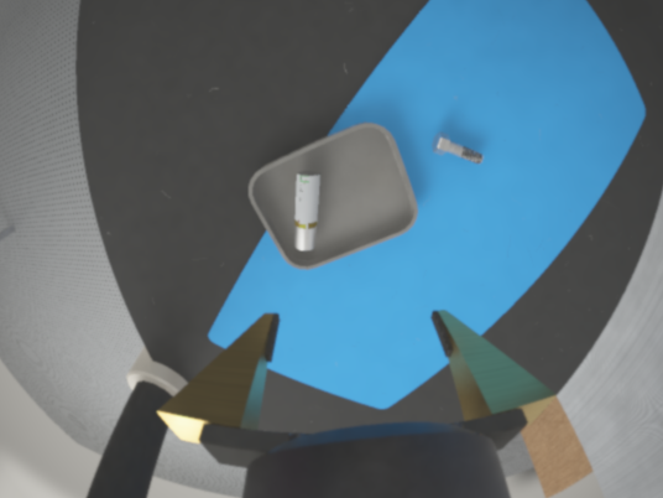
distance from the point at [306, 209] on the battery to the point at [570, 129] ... 22 cm
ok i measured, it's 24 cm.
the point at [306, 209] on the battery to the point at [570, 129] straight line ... 24 cm
